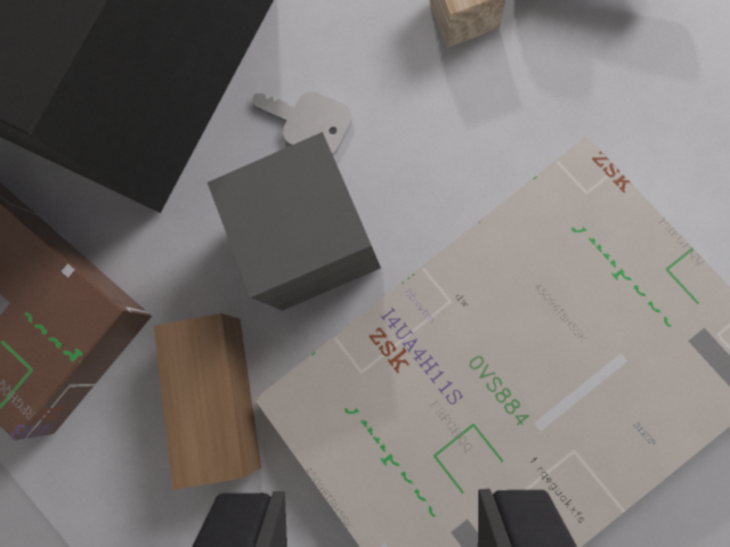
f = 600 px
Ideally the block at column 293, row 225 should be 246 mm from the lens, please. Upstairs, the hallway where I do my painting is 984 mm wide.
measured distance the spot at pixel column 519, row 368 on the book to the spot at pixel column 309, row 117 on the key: 146 mm
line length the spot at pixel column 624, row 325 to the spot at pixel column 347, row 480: 125 mm
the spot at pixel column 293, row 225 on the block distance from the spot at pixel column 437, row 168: 82 mm
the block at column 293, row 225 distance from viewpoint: 222 mm
